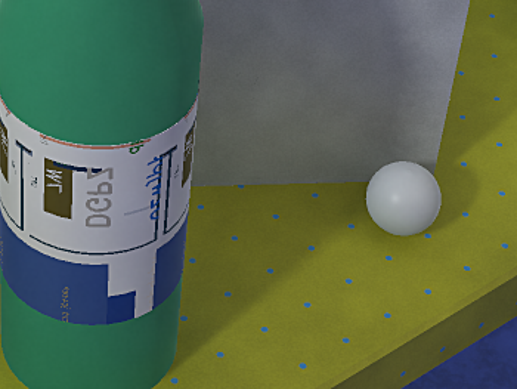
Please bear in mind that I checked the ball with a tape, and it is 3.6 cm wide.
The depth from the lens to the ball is 80.9 cm.
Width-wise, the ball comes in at 3.6 cm.
